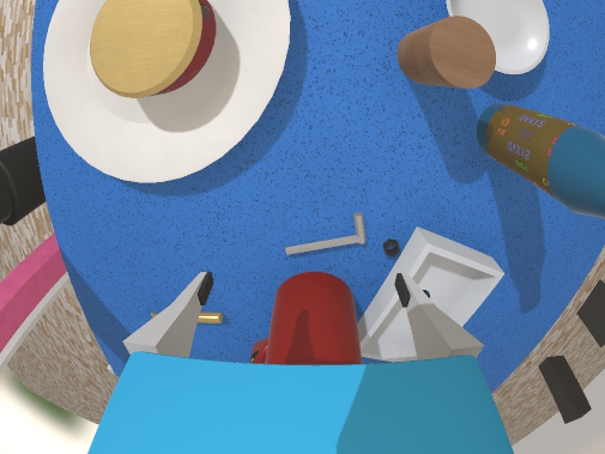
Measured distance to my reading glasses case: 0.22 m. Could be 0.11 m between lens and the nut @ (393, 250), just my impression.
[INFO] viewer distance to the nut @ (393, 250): 0.24 m
